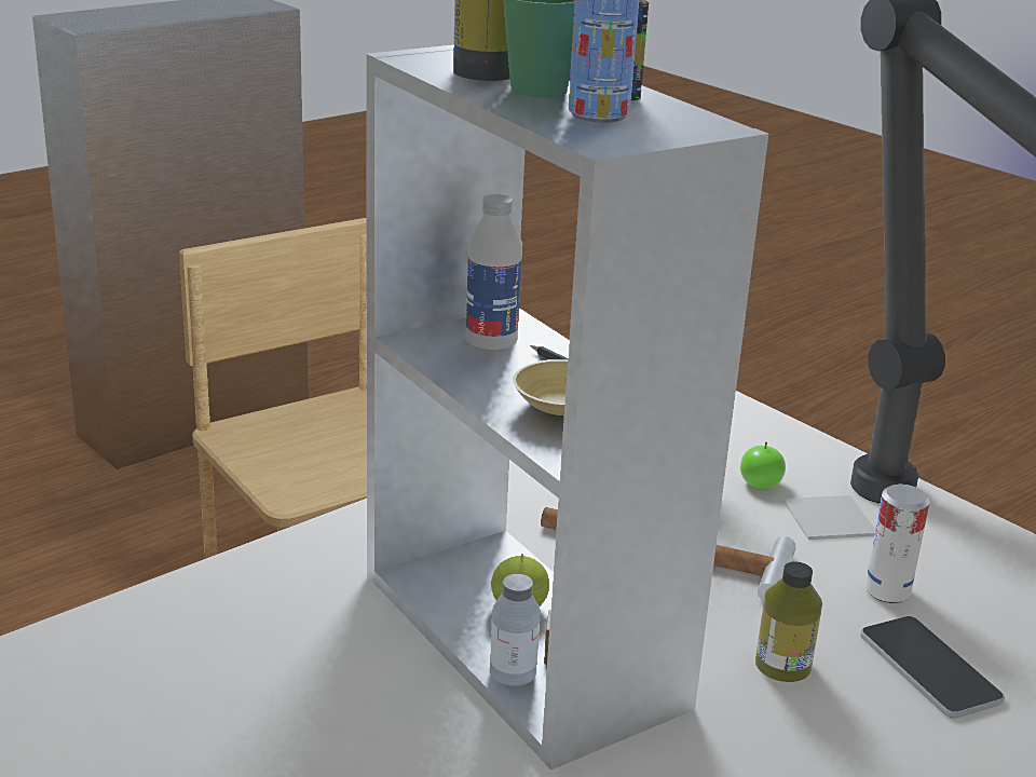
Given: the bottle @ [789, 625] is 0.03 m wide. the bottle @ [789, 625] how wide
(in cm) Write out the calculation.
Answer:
True size ≈ 3.0 cm (from the question)
No estimate is needed, so the answer is 3.0 cm.
